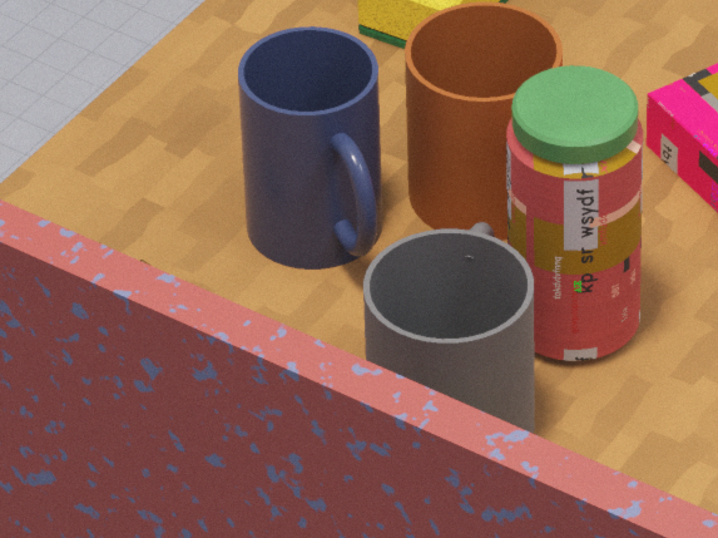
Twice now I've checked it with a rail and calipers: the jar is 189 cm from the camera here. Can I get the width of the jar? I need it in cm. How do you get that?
Distance ≈ 189.0 cm (as stated)
Edges: (508, 213), (640, 213)
Span in the image = 640 − 508 = 132 px
Focal length ≈ 4650 px
True span = distance × span in the image / focal length = 189.0 × 132 / 4650 = 5.4 cm
